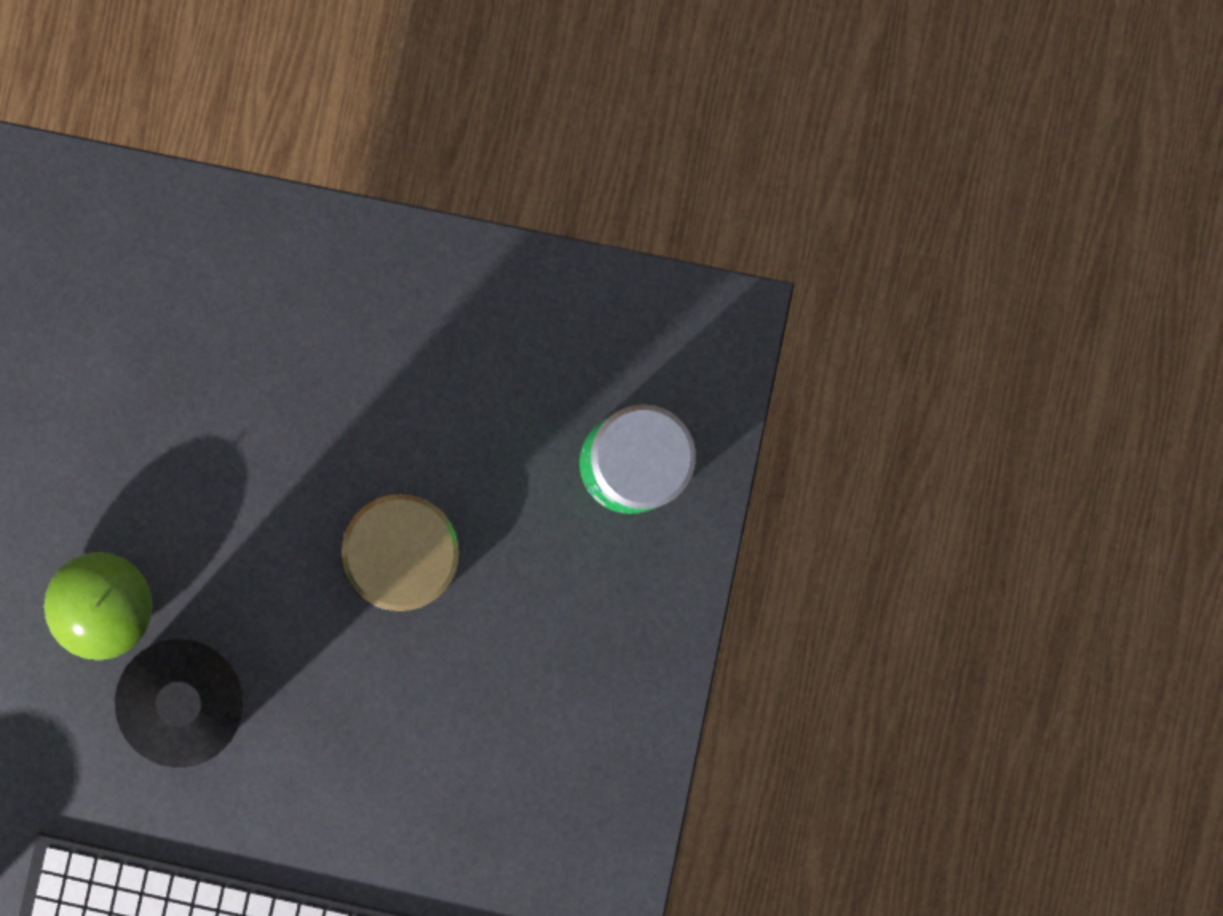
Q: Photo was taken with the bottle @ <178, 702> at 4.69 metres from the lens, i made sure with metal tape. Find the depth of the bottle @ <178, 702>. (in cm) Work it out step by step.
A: Distance from the camera ≈ 469.0 cm (given)
No estimate is needed, so the answer is 469.0 cm.
